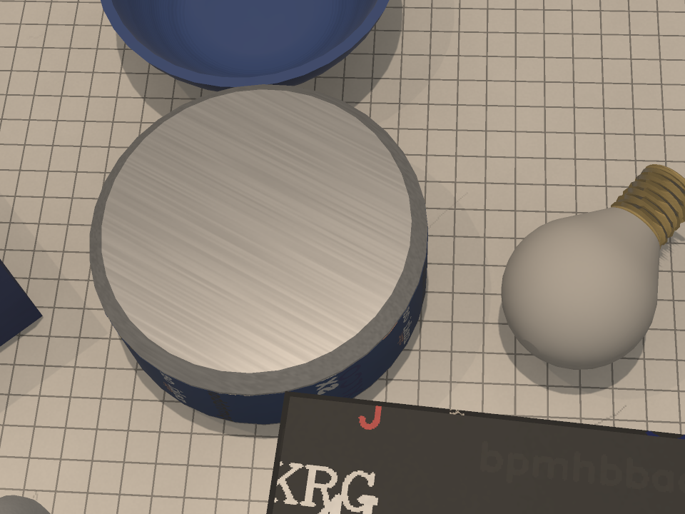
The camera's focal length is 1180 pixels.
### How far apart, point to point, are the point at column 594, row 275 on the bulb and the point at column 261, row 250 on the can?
about 80 mm

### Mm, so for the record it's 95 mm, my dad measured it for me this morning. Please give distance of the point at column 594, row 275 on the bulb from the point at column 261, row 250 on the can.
95 mm

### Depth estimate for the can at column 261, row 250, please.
about 342 mm

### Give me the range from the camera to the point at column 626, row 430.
about 158 mm

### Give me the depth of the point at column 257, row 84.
about 374 mm

